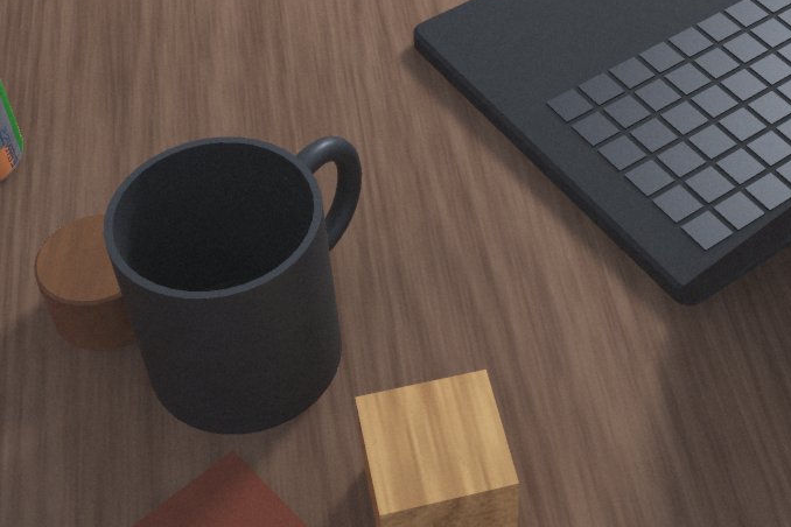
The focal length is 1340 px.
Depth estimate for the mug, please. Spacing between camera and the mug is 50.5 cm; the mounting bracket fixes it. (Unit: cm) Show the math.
Depth = 50.5 cm (from the question)
So the depth is 50.5 cm.
